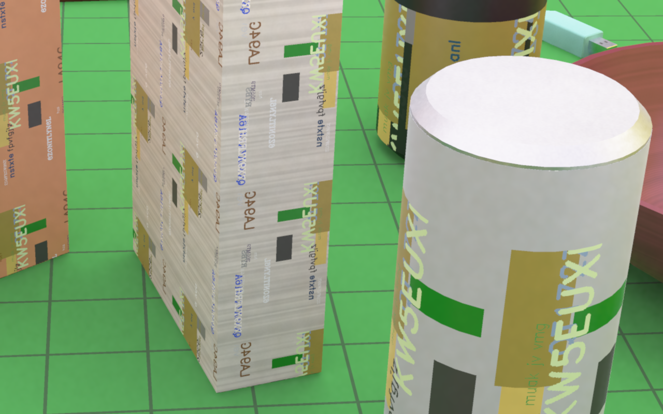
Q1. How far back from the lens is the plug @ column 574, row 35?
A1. The range from the camera to the plug @ column 574, row 35 is 749 millimeters.

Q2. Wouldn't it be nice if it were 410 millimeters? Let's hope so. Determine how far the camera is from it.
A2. Along the camera's viewing axis, the plug @ column 574, row 35 is 749 millimeters out.

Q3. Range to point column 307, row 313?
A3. Relative to the camera, point column 307, row 313 sits at a depth of 487 millimeters.

